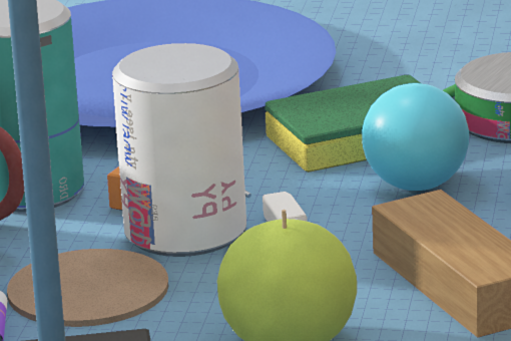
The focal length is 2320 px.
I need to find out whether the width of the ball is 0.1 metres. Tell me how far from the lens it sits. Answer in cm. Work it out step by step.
Actual size ≈ 6.5 cm
Edges: (362, 136), (468, 136)
Apparent size = 468 - 362 = 106 px
Distance from the camera = focal length · actual size / apparent size = 2320 · 6.5 / 106 = 142.3 cm
